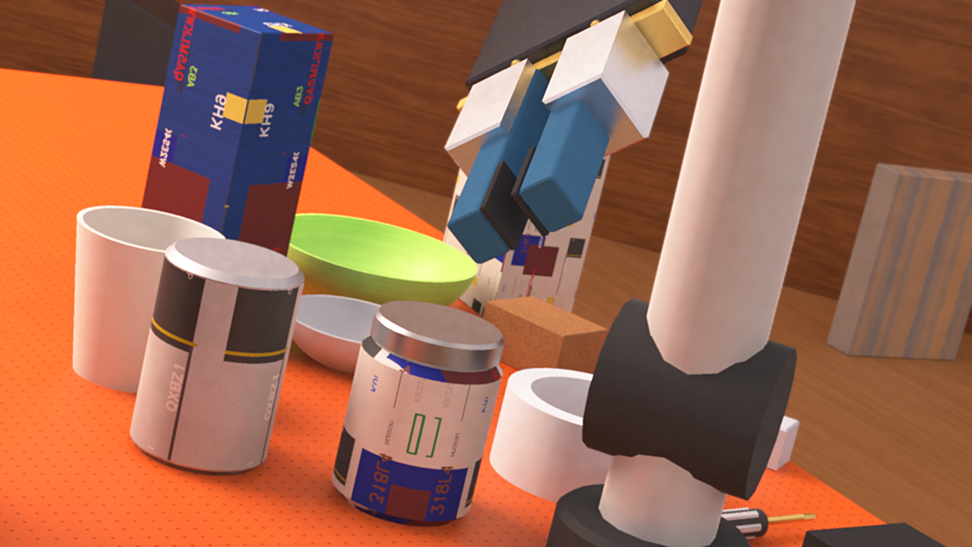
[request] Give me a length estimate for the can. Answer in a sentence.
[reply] The true length of the can, not its pixel size, is 12.5 cm.
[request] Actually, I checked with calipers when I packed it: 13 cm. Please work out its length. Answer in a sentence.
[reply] The overall length of the can works out to 13 cm.
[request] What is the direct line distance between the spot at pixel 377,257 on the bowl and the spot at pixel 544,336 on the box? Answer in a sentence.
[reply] The Euclidean distance from the spot at pixel 377,257 on the bowl to the spot at pixel 544,336 on the box measures 19.1 cm.
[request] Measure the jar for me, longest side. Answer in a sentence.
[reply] The longest visible dimension of the jar is 12.2 cm.
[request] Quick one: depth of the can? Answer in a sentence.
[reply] The range from the camera to the can is 112.2 cm.
